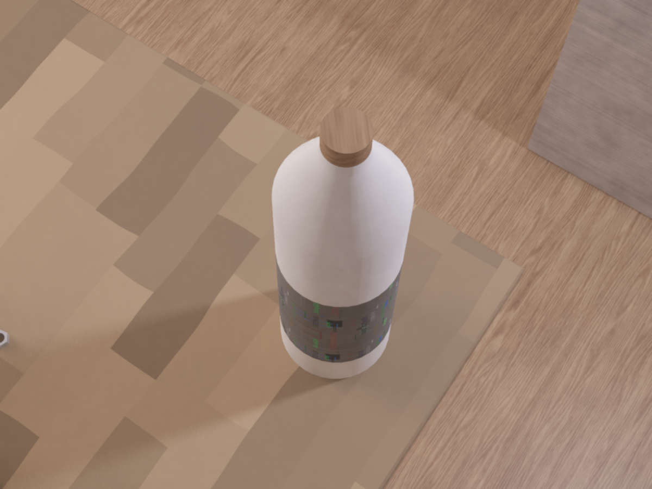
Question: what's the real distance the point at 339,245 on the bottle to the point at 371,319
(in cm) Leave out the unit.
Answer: 13

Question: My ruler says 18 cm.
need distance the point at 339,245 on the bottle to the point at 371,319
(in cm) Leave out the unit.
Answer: 18

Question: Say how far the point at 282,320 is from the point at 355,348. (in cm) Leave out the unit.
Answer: 8.7

